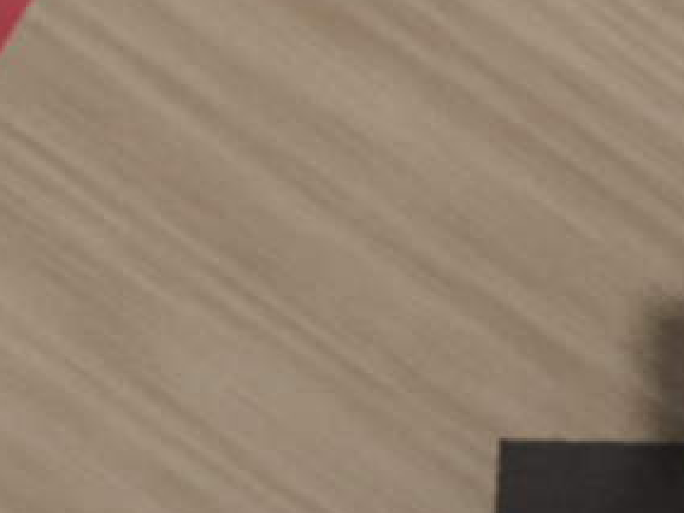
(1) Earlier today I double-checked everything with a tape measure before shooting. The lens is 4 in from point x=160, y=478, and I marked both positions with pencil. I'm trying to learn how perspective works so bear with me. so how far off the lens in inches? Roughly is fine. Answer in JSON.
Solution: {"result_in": 4}
